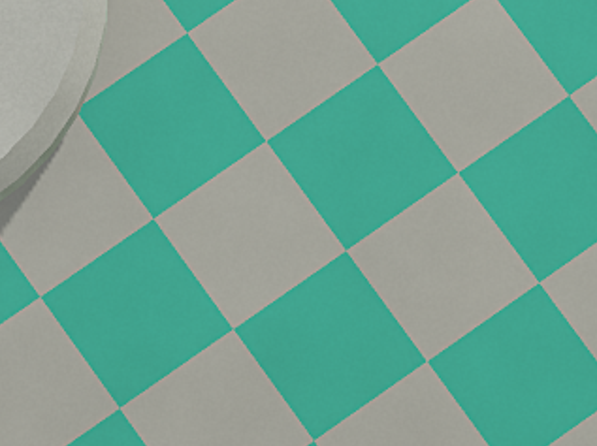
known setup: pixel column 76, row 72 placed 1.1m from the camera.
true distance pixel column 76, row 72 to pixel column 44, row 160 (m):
0.024
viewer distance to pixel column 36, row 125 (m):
1.095
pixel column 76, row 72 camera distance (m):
1.1
